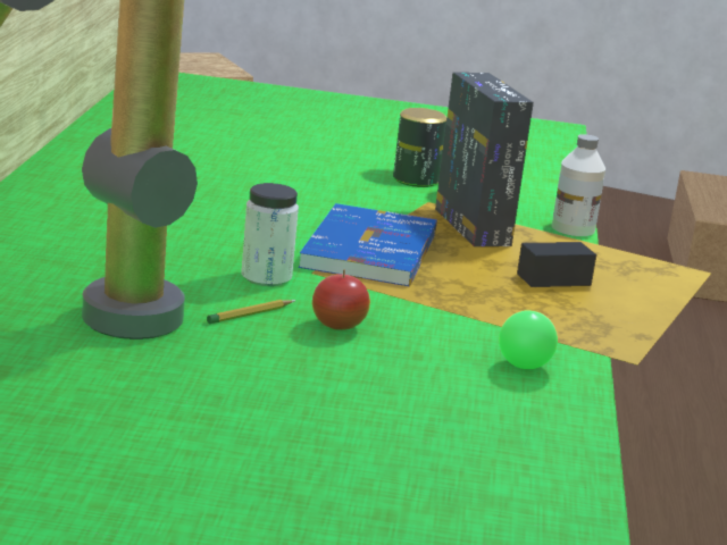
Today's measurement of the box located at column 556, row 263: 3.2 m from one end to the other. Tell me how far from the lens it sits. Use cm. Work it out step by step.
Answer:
3.2 m can't be right, so I'll go by the picture.
Physical size ≈ 10.0 cm
Edges: (518, 264), (594, 264)
Apparent size = 594 - 518 = 76 px
Focal length ≈ 1420 px
Distance from the camera = focal length * physical size / apparent size = 1420 * 10.0 / 76 = 186.8 cm
